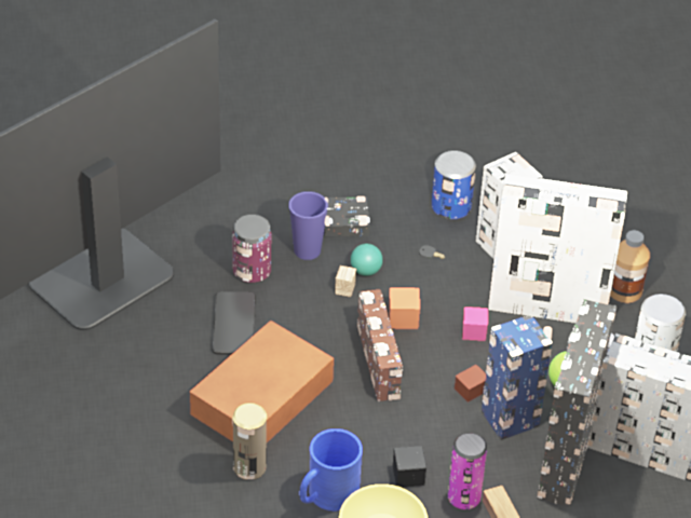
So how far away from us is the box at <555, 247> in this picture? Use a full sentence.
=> The camera is separated from the box at <555, 247> by 3.29 metres.
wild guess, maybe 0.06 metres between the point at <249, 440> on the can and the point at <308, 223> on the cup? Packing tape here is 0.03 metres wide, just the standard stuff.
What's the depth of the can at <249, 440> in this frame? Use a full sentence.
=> Along the camera's viewing axis, the can at <249, 440> is 3.06 metres out.
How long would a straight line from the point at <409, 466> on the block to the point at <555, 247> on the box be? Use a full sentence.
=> The point at <409, 466> on the block and the point at <555, 247> on the box are 0.47 metres apart.
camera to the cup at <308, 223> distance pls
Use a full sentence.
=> The cup at <308, 223> is at a depth of 3.43 metres.
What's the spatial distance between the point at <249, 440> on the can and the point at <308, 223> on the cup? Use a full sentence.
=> The straight-line distance between the point at <249, 440> on the can and the point at <308, 223> on the cup is 0.51 metres.
